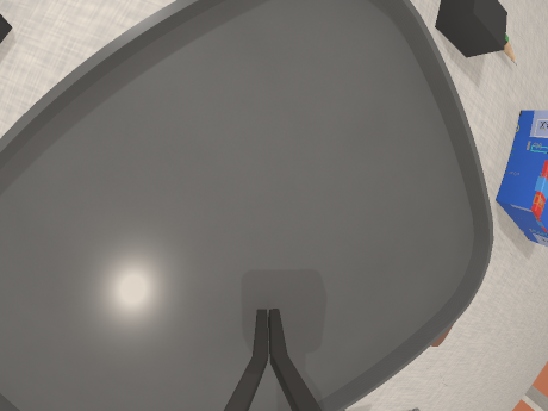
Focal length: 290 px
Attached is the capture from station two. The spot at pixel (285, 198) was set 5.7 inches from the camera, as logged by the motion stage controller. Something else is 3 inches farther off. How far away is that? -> That would be 8.7 inches.
